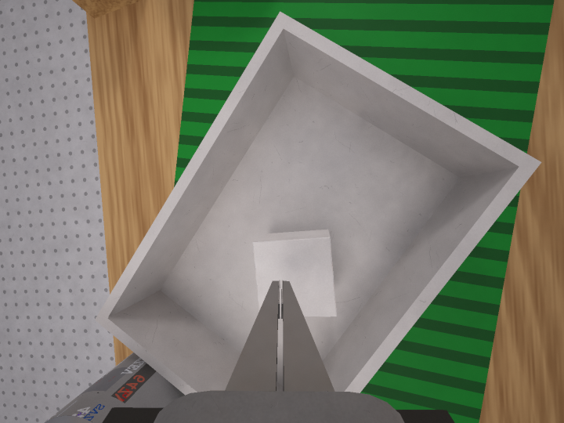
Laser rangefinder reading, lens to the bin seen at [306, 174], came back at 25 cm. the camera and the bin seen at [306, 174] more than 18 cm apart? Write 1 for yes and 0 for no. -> 1
